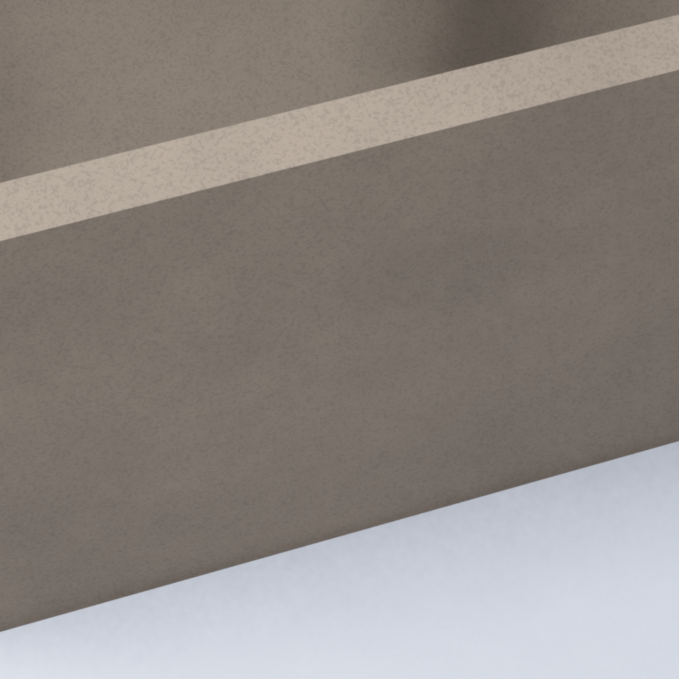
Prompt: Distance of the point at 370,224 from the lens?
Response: 23.7 in

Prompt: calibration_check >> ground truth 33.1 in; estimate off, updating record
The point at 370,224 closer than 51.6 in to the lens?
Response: yes

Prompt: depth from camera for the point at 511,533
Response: 39.8 in

